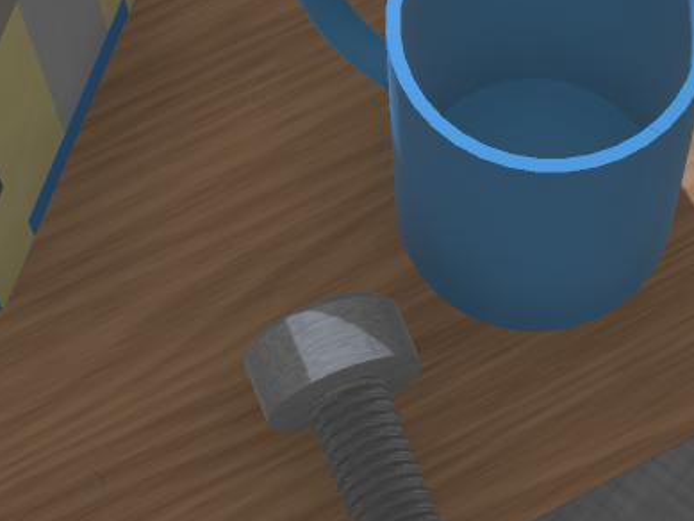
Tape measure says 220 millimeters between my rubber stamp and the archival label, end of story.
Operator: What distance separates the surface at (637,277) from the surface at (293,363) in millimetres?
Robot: 88 millimeters
